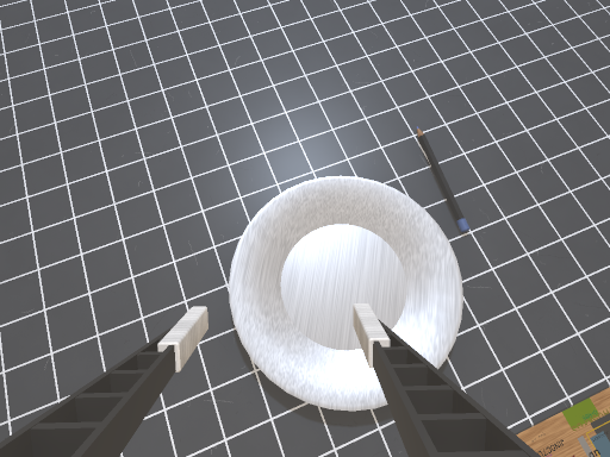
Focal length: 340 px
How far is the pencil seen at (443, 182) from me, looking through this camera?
31.3 centimeters
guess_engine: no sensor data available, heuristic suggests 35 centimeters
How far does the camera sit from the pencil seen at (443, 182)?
31.3 centimeters
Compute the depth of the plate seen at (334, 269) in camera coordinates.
28.9 centimeters
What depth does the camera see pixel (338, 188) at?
30.1 centimeters
